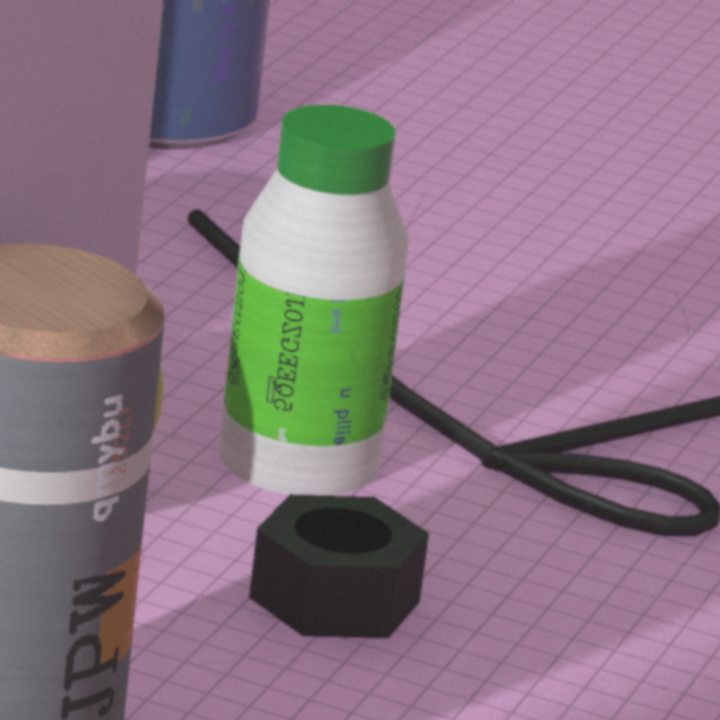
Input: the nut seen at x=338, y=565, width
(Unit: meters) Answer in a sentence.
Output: The nut seen at x=338, y=565 measures 0.043 m across.
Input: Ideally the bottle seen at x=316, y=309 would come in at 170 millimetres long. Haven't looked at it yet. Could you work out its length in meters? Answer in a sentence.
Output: The overall length of the bottle seen at x=316, y=309 works out to 0.104 m.
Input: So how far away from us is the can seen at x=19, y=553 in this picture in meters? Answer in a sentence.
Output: In camera coordinates, the can seen at x=19, y=553 has a depth of 0.9 m.
